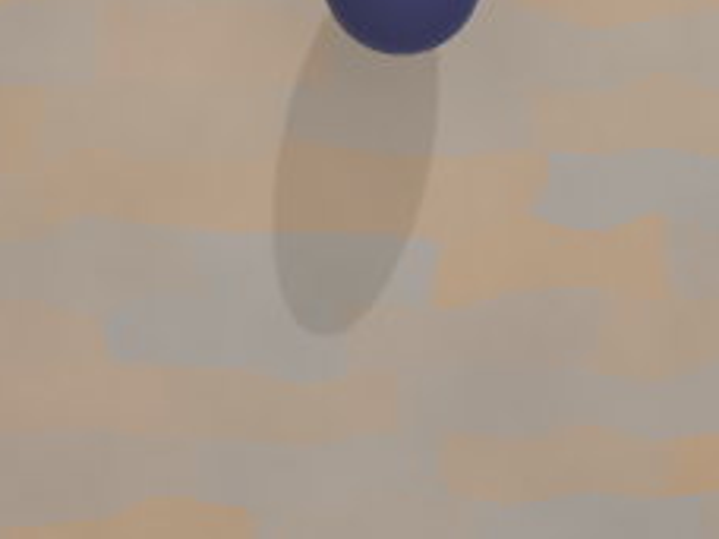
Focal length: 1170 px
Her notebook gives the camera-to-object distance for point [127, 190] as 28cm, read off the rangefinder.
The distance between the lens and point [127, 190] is 28cm.
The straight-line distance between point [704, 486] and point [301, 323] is 11cm.
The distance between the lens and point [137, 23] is 27cm.
